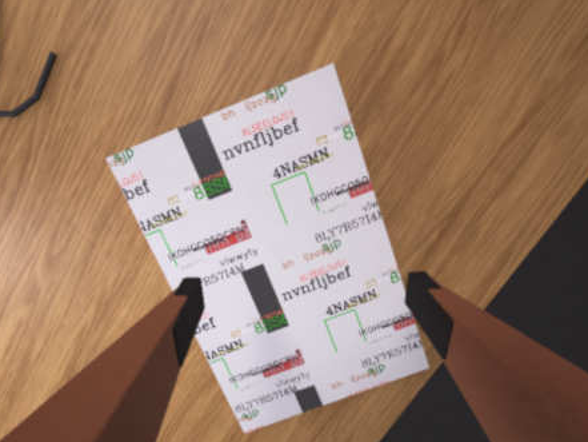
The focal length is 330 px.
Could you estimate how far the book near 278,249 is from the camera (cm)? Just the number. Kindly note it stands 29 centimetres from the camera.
29
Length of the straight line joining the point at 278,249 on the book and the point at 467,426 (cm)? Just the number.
146
